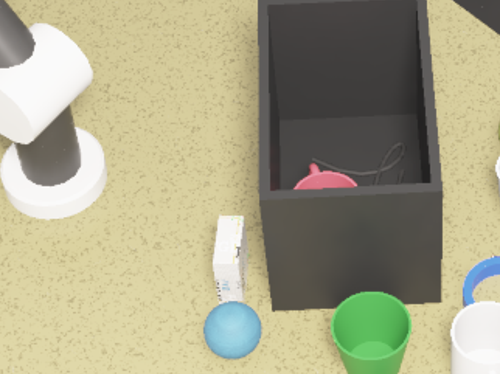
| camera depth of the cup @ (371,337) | 6.9 ft |
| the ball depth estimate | 6.7 ft |
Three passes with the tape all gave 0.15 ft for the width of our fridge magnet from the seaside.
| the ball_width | 0.2 ft |
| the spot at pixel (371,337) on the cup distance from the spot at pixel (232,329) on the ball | 0.5 ft |
